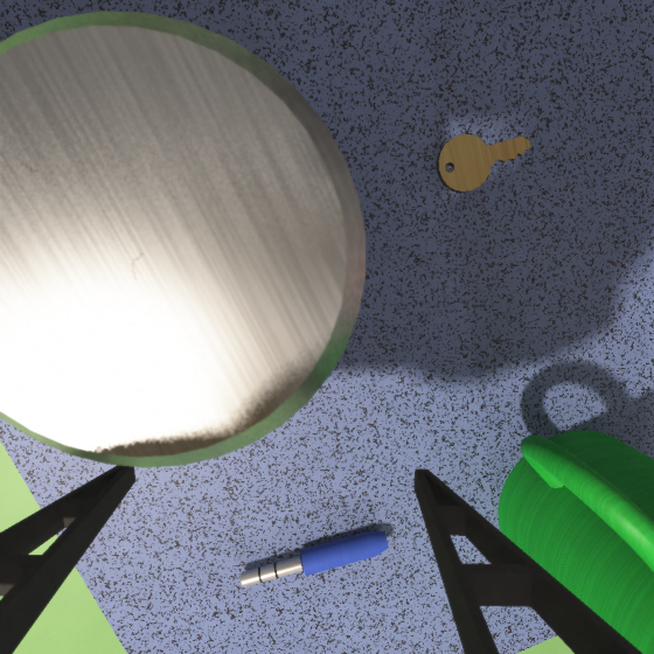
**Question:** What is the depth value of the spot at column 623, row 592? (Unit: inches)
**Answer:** Roughly 5.2 inches from the viewpoint.

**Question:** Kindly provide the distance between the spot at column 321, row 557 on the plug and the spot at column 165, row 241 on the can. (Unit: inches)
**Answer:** 6.8 inches

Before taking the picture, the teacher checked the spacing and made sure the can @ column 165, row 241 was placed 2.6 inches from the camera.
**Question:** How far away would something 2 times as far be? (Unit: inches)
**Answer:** It works out to 5.2 inches.

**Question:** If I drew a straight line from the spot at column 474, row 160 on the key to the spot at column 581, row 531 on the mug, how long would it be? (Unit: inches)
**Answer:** Straight line: 6.2 inches.

